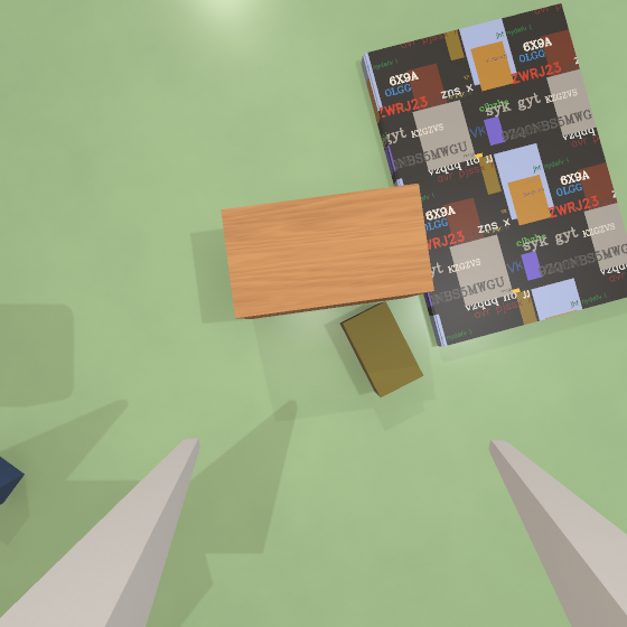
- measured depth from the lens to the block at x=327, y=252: 0.195 meters.
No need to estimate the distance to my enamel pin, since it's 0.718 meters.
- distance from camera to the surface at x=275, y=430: 0.249 meters.
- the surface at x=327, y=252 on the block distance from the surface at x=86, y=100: 0.195 meters.
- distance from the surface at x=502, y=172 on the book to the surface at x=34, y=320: 0.308 meters.
